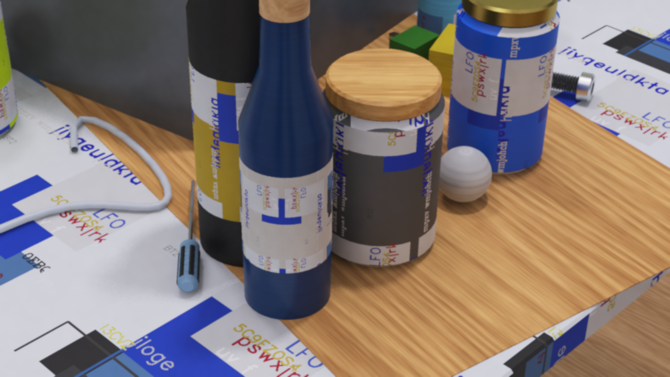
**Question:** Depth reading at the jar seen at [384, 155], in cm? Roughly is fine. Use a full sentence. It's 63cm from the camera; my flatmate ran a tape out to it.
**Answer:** Along the camera's viewing axis, the jar seen at [384, 155] is 63cm out.

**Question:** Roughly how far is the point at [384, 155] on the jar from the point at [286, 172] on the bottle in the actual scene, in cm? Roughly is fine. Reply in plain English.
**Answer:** Straight-line distance, the point at [384, 155] on the jar to the point at [286, 172] on the bottle: 7cm.

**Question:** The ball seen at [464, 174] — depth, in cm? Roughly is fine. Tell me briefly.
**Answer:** The ball seen at [464, 174] is at a depth of 71cm.

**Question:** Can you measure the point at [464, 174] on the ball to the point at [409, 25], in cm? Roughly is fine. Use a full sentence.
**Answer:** The vector from the point at [464, 174] on the ball to the point at [409, 25] has a length of 25cm.

